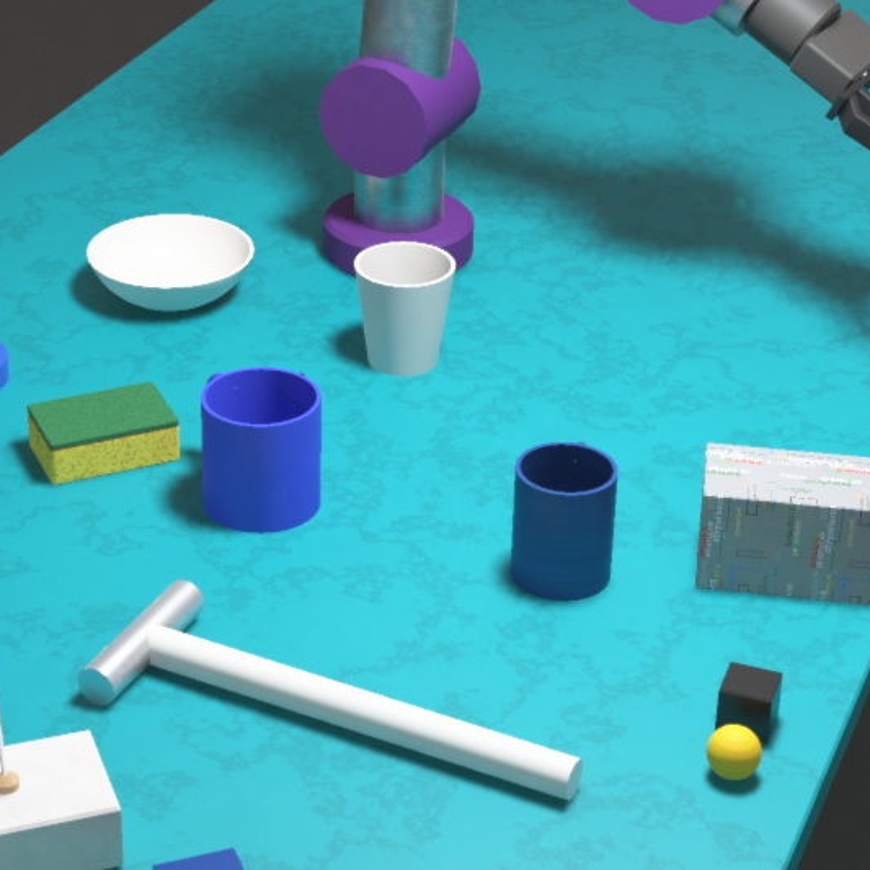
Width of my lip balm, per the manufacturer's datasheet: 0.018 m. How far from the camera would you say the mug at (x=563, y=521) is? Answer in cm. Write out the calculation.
Real size ≈ 10.5 cm
Opposite edges: (560, 600), (567, 443)
Size in pixels = √((567 − 560)² + (600 − 443)²) = 157 px
Focal length ≈ 2440 px
Distance from the camera = focal length × real size / size in pixels = 2440 × 10.5 / 157 = 163.2 cm
